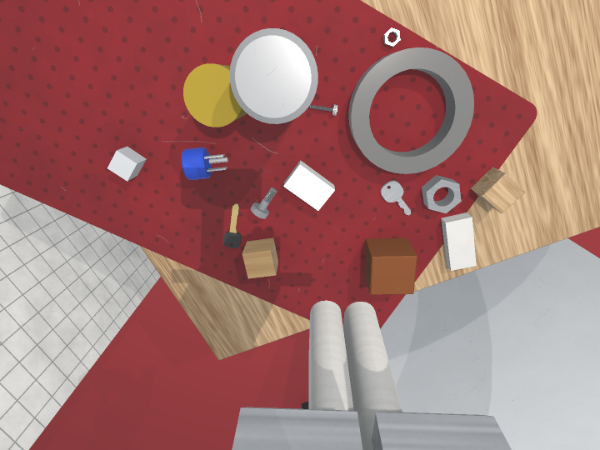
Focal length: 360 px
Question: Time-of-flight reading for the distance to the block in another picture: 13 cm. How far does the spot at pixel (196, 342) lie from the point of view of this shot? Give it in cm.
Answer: 163 cm.

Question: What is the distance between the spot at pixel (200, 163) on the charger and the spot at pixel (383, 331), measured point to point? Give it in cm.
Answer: 70 cm.

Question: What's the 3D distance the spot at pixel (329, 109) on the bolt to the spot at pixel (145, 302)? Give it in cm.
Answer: 147 cm.

